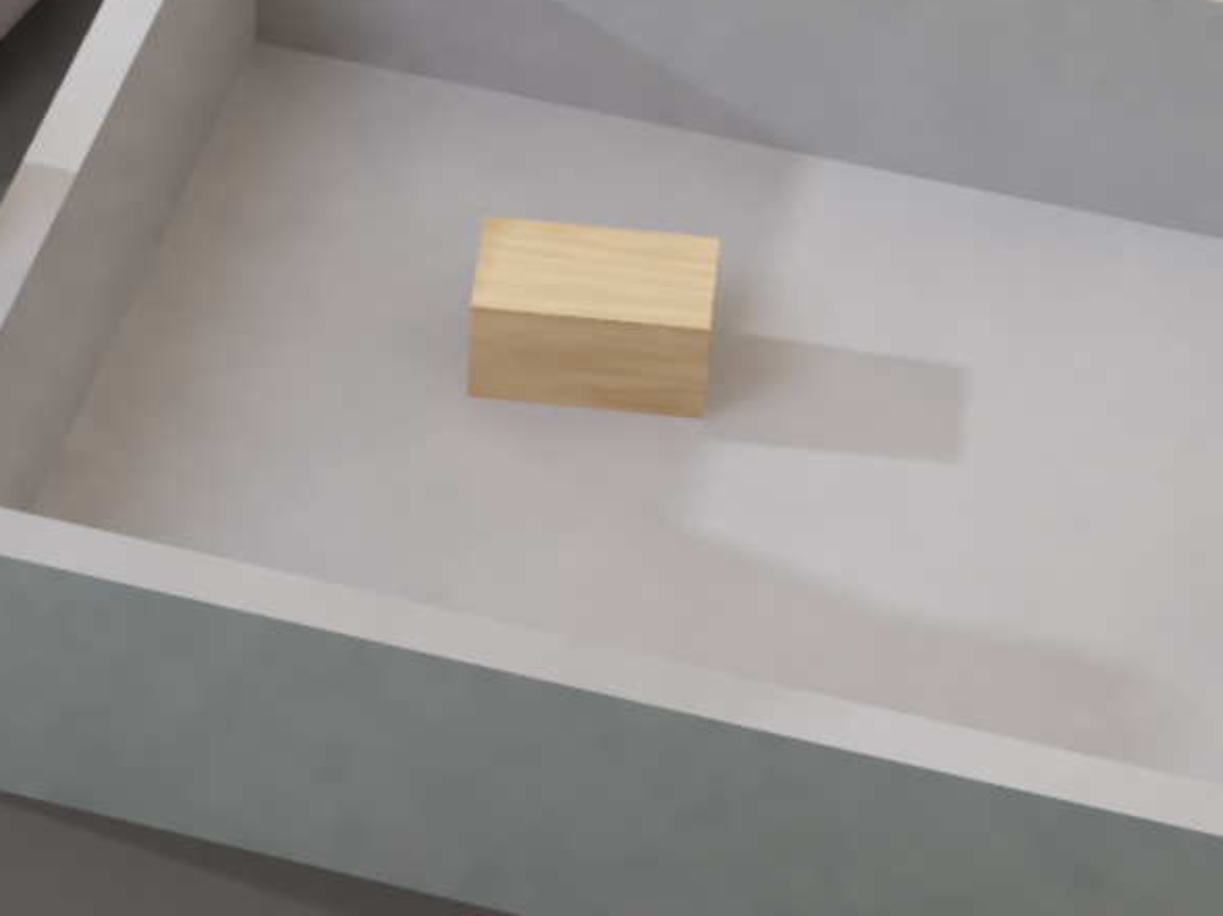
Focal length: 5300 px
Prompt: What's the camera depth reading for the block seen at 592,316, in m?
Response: 1.2 m

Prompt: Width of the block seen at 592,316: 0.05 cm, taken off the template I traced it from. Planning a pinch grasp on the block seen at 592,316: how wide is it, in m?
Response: 0.05 cm can't be right. It looks like about 0.05 m.

